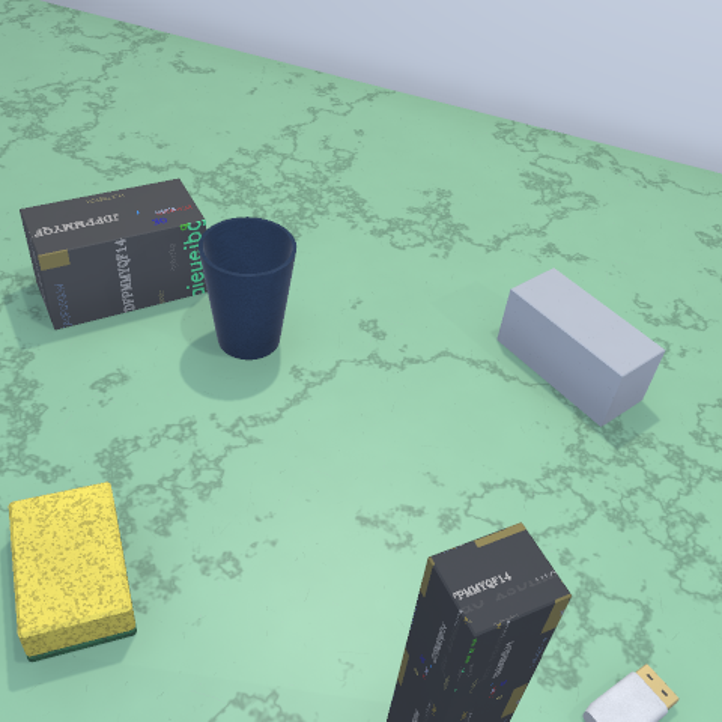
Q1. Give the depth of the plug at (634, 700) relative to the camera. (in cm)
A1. 47.8

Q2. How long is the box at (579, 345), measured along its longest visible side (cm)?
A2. 12.6

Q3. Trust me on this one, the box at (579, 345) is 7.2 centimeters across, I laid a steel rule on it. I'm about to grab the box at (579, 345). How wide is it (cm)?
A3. 7.2

